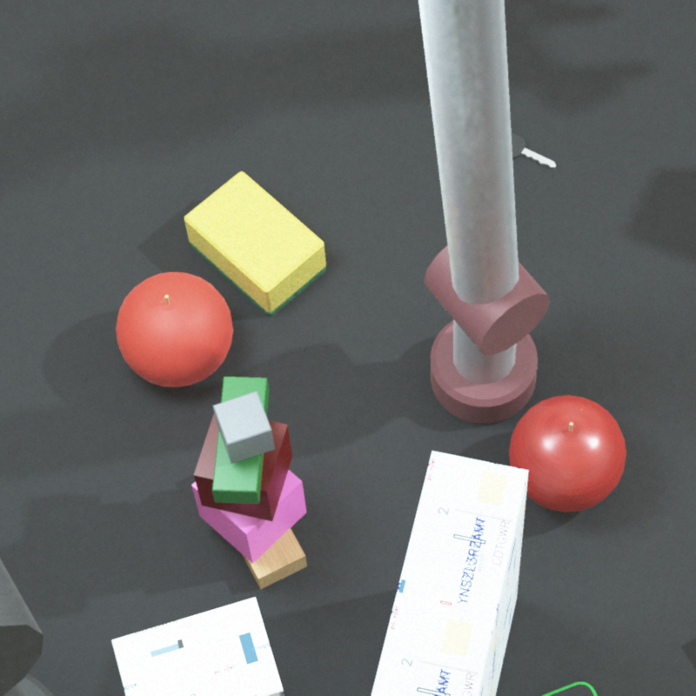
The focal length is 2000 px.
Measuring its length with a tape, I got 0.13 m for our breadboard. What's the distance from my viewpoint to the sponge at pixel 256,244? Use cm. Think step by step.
True span ≈ 10.0 cm
Edge pixels: (206, 198), (305, 287)
Apparent span = √((305 - 206)² + (287 - 198)²) = 133 px
Distance from the camera = focal length × true span / apparent span = 2000 × 10.0 / 133 = 150.4 cm
